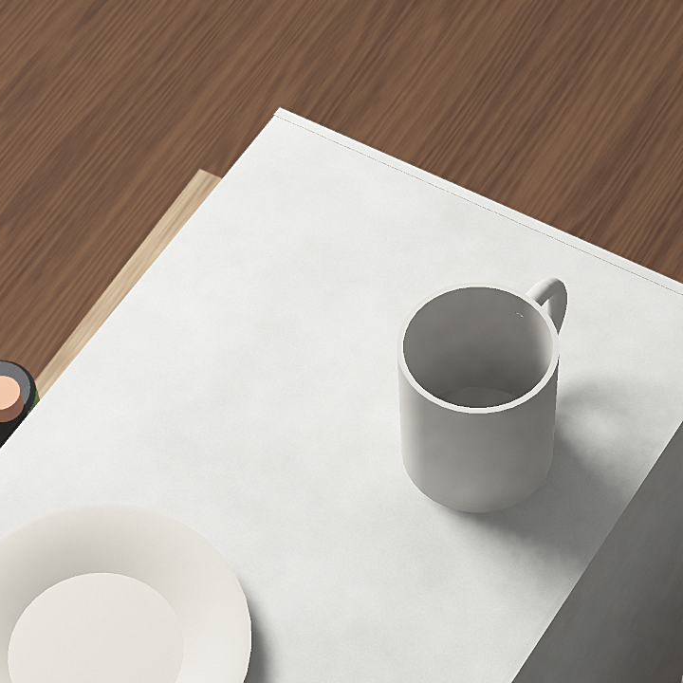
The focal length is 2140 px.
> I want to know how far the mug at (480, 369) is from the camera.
1122 mm.
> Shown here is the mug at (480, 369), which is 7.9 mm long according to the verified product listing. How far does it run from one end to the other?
It looks closer to 119 mm, so I'd double-check that 7.9 mm.
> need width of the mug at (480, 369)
76 mm.
